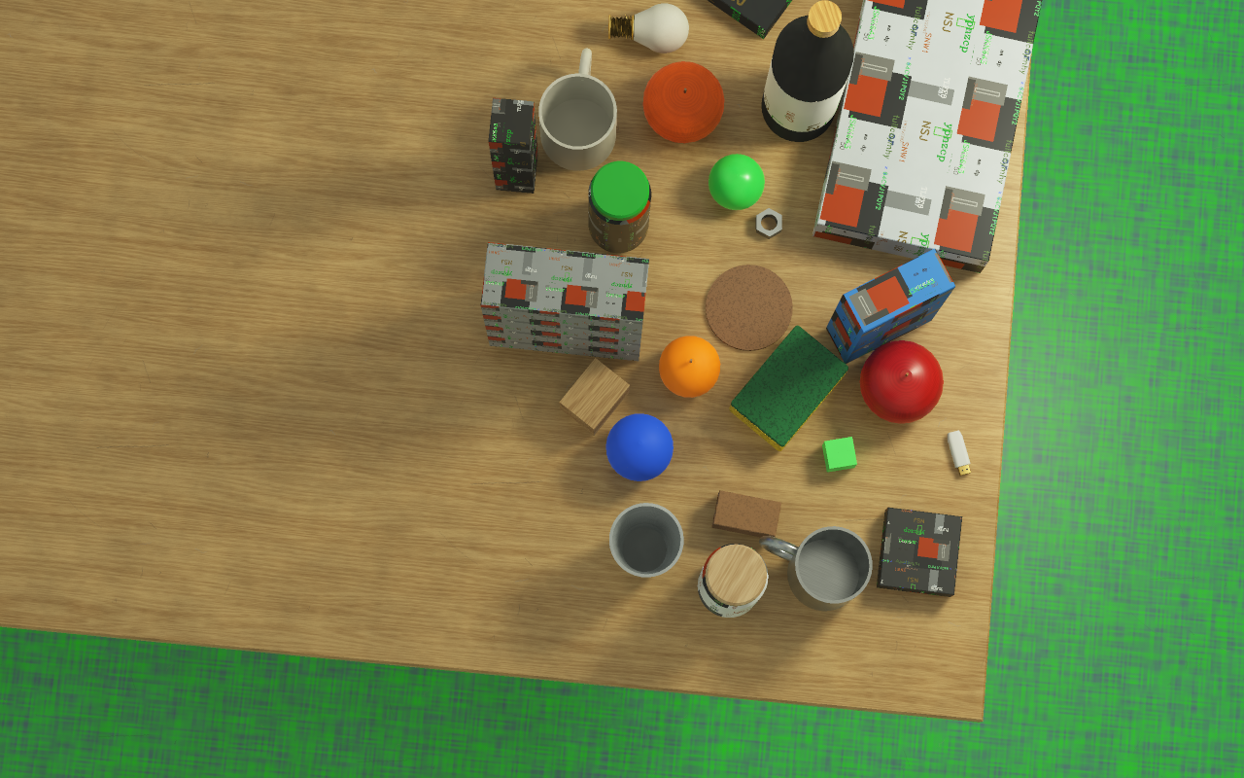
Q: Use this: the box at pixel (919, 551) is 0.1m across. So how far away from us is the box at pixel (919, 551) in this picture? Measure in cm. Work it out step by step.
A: Physical size ≈ 10.0 cm (given)
Endpoints: (880, 547), (958, 556)
Size in the image = √((958 − 880)² + (556 − 547)²) = 79 px
Focal length ≈ 2530 px
Depth = focal length × physical size ÷ size in the image = 2530 × 10.0 ÷ 79 = 320.3 cm
